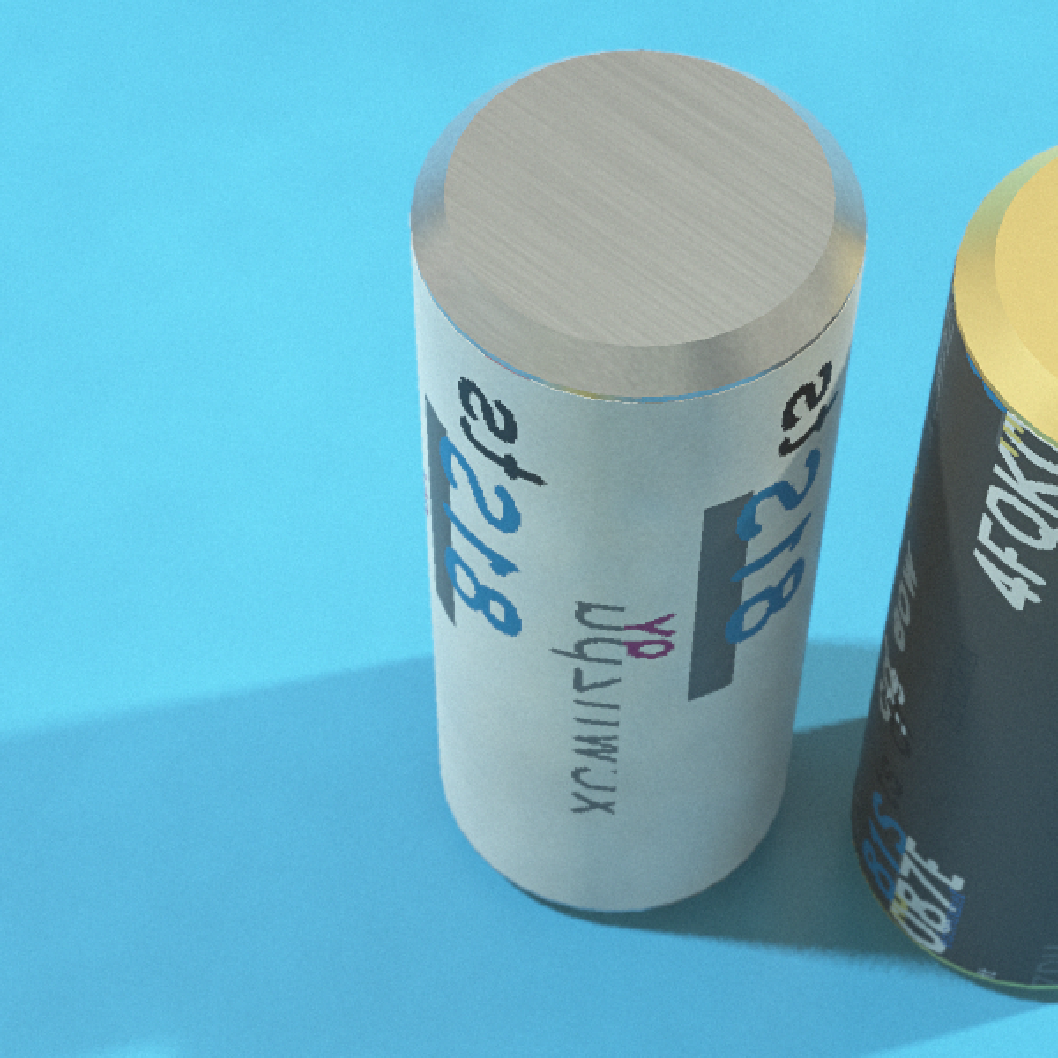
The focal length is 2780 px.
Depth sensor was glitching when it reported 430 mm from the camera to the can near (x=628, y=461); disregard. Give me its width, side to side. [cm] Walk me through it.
Depth ≈ 34.7 cm
Endpoints: (425, 481), (829, 481)
Apparent size = 829 - 425 = 404 px
Actual size = depth × apparent size / focal length = 34.7 × 404 / 2780 = 5.0 cm
